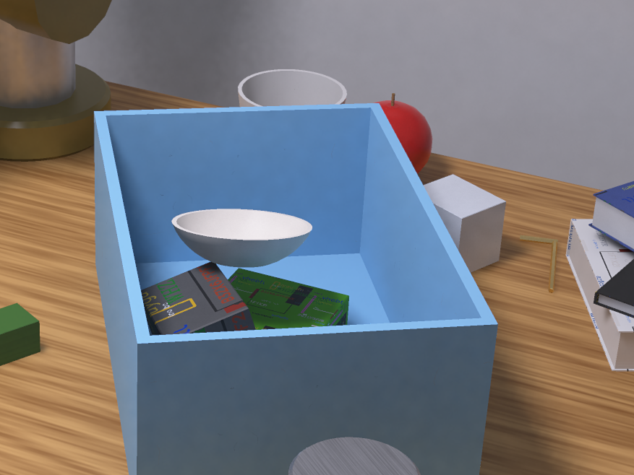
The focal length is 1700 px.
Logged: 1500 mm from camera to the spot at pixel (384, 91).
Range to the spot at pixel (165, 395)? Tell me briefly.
The range from the camera to the spot at pixel (165, 395) is 818 mm.

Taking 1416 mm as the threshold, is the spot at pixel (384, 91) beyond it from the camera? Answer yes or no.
yes

